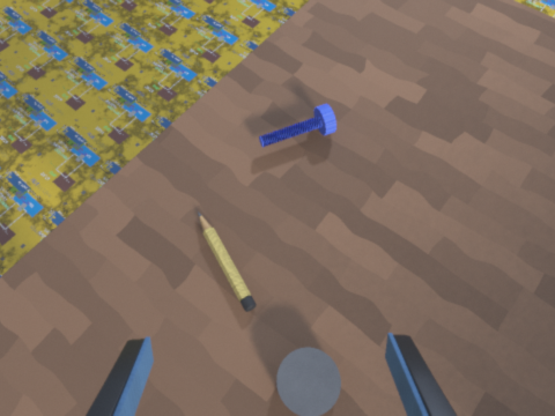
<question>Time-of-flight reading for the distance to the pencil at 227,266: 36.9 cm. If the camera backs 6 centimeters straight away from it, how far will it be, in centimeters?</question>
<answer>42.9</answer>
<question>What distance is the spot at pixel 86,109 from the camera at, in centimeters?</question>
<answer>130.1</answer>
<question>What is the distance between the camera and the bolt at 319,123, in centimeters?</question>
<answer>42.8</answer>
